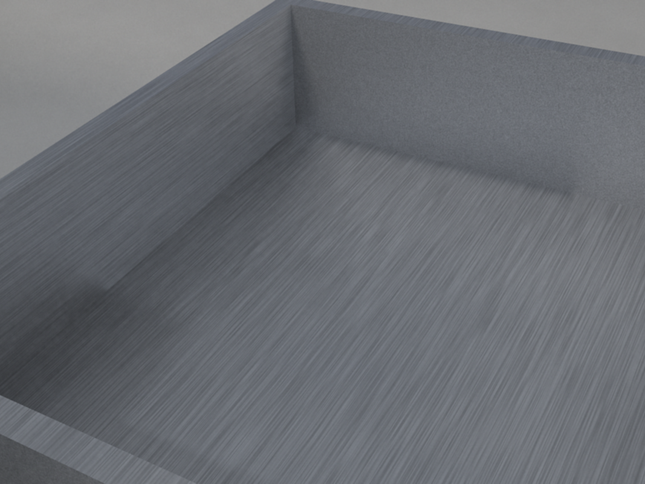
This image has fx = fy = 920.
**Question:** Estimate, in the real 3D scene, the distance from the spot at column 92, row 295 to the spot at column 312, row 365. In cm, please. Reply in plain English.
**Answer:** Roughly 7.6 centimeters.

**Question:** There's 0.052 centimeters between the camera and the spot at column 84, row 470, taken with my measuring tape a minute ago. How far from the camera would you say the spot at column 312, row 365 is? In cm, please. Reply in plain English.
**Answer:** Close to 26.2 centimeters.

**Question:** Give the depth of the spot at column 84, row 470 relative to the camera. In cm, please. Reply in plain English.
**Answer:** Roughly 16.4 centimeters. The 0.052 centimeters figure must have the wrong number or unit.

